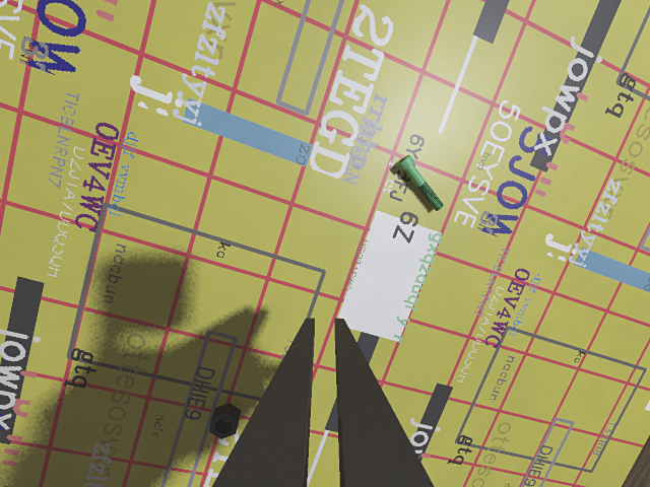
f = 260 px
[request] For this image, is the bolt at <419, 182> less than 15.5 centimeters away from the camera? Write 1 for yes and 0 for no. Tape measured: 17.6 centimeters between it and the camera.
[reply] 0
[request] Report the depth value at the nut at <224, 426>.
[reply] 19.5 centimeters
